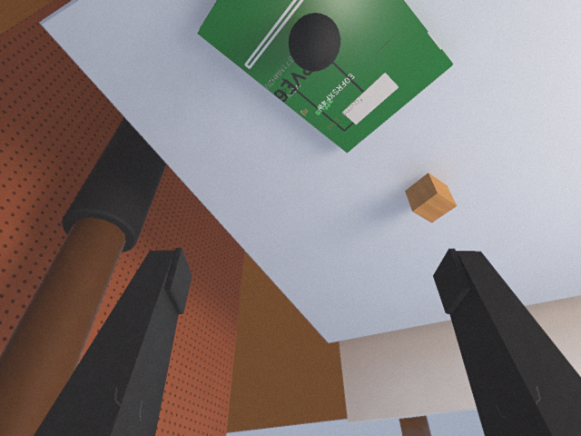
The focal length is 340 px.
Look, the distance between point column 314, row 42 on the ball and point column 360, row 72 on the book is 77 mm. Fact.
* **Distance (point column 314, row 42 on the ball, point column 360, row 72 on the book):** 77 mm.
